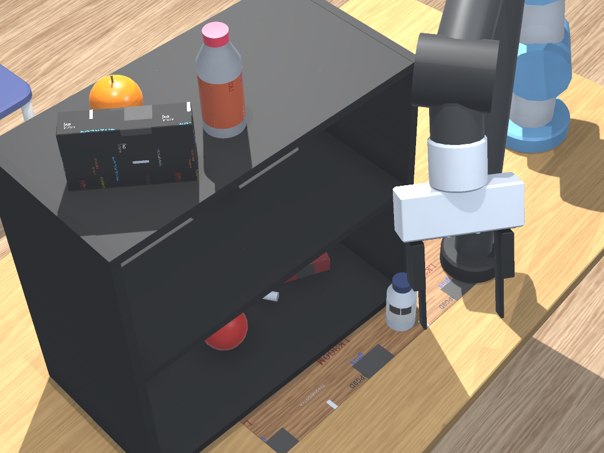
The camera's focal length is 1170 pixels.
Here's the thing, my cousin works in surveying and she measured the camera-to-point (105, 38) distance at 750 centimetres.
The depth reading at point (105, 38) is 750 centimetres.
